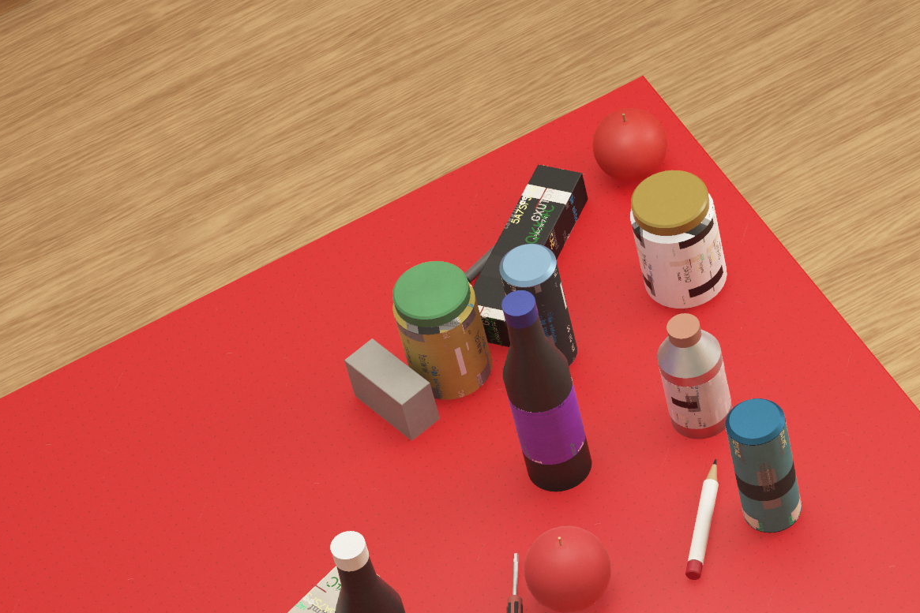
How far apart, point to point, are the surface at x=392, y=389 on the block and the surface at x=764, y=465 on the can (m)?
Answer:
0.39 m or so.
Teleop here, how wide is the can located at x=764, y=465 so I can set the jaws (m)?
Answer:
I'd estimate 0.05 m.
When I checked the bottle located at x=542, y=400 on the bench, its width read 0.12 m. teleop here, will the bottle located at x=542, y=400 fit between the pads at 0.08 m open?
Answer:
no
